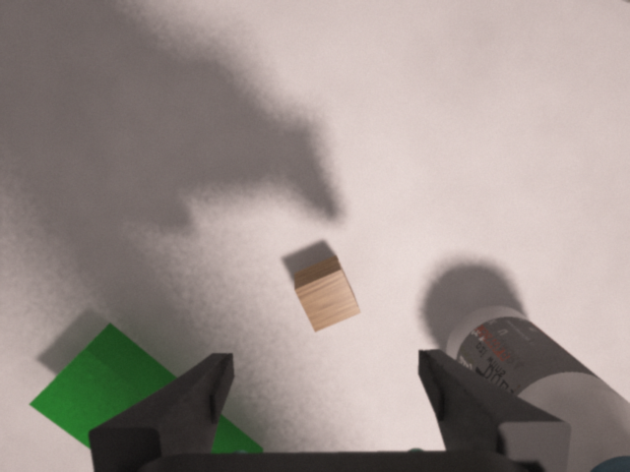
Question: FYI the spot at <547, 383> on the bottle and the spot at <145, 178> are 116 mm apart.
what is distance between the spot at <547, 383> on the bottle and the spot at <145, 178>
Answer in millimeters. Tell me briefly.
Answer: 116 mm

